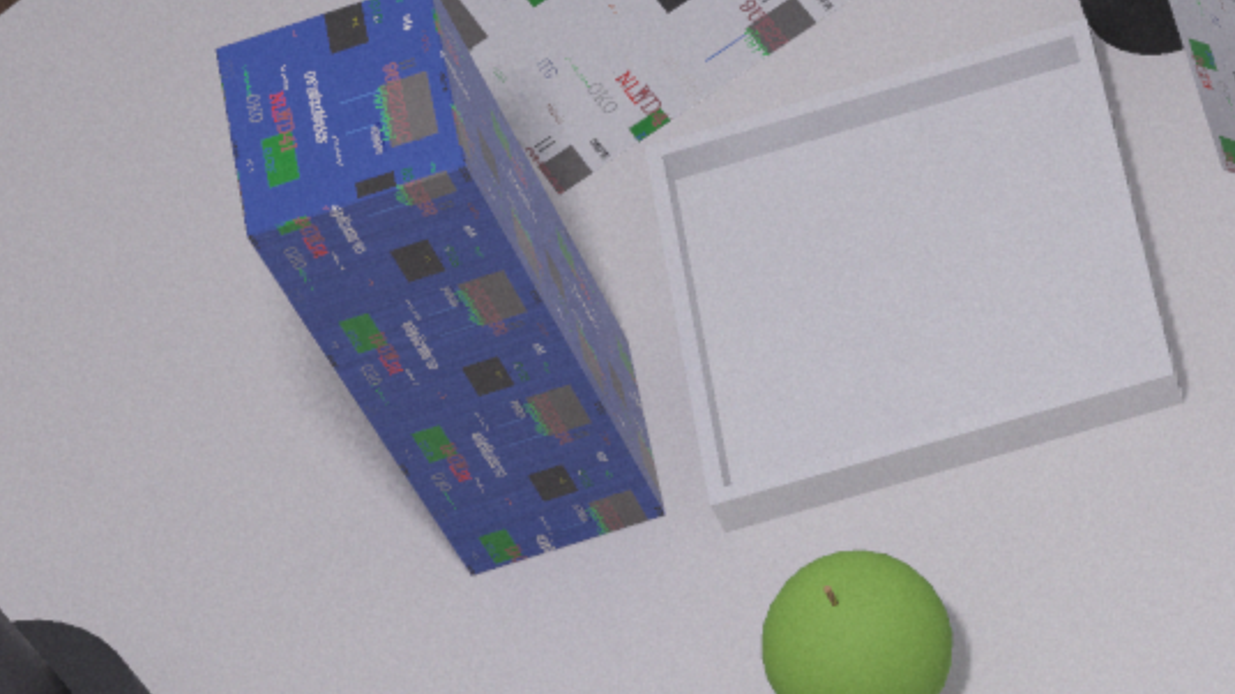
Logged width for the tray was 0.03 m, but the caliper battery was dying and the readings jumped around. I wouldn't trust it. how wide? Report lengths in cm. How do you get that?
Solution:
Distance ≈ 161.9 cm
Opposite edges: (680, 339), (1134, 210)
Span in the image = √((1134 − 680)² + (339 − 210)²) = 472 px
Focal length ≈ 4560 px
True span = distance × span in the image ÷ focal length = 161.9 × 472 ÷ 4560 = 16.8 cm
